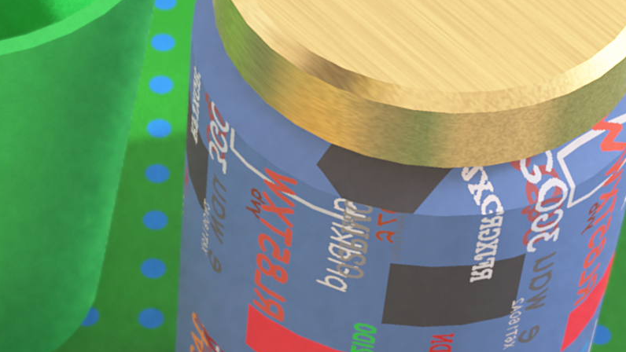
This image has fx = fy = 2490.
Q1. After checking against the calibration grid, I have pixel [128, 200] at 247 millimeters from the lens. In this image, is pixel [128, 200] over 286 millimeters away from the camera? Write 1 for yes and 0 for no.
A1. 0

